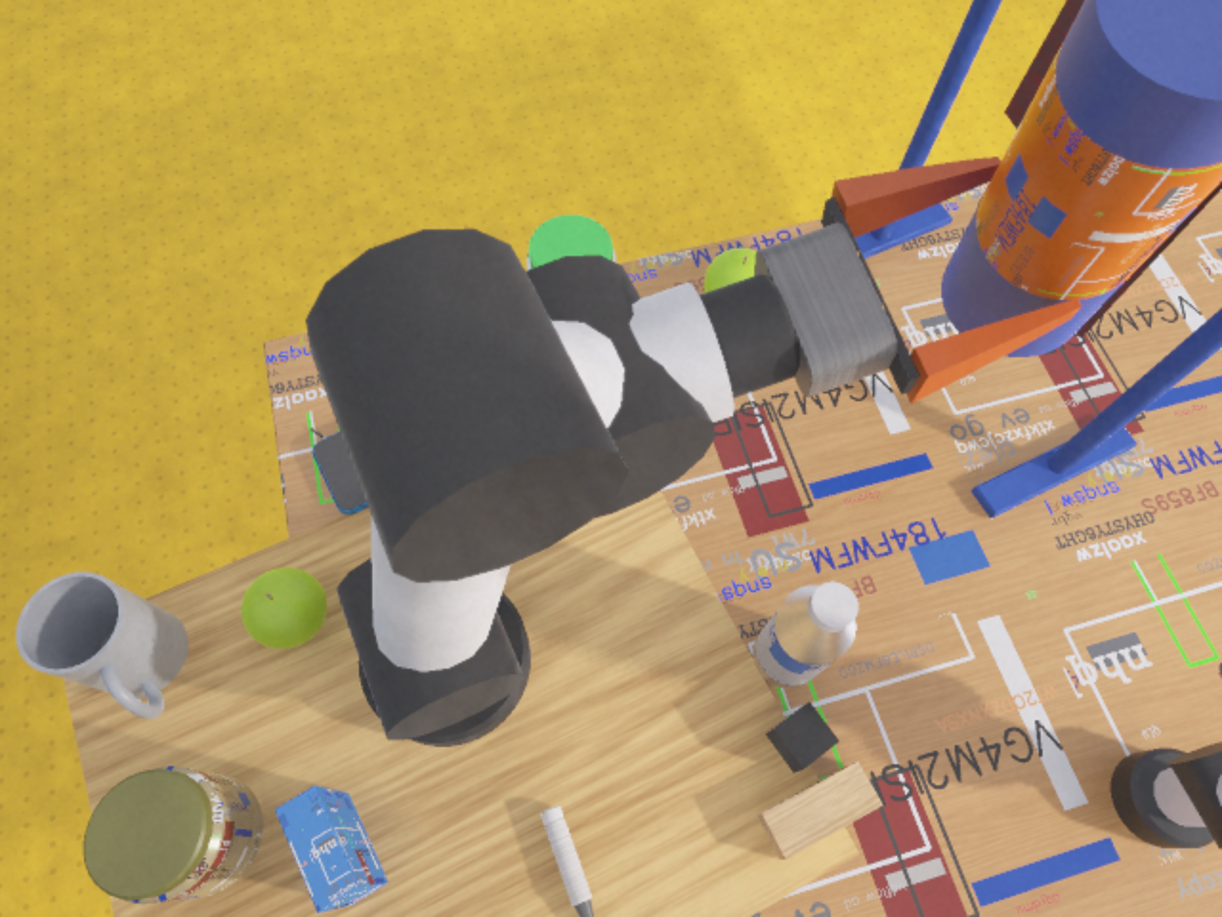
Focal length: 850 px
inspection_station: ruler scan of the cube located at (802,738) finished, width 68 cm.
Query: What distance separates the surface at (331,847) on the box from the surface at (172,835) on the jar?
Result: About 9.9 cm
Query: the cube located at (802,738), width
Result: It looks closer to 4 cm, so I'd double-check that 68 cm.
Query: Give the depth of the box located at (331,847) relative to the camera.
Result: About 55 cm
